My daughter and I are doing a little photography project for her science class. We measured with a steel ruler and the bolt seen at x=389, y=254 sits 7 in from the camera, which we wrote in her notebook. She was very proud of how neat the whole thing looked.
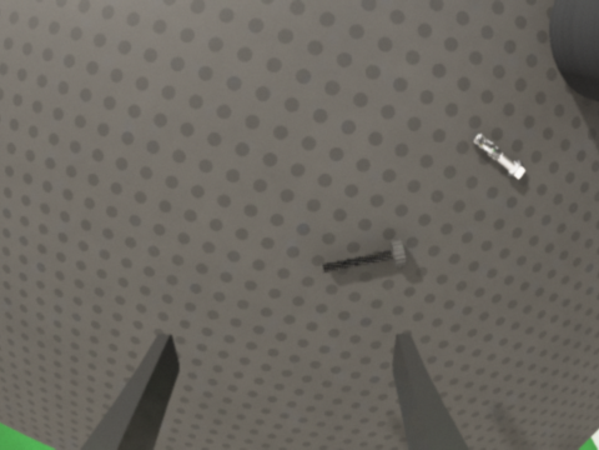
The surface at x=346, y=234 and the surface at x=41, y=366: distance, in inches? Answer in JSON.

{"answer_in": 8.4}

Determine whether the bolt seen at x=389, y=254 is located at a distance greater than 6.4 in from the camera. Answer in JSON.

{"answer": true}

